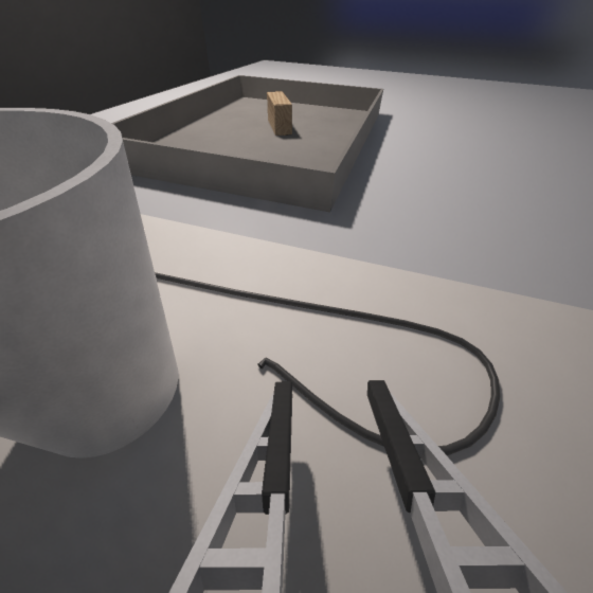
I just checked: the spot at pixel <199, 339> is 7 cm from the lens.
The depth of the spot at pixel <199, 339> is 7 cm.
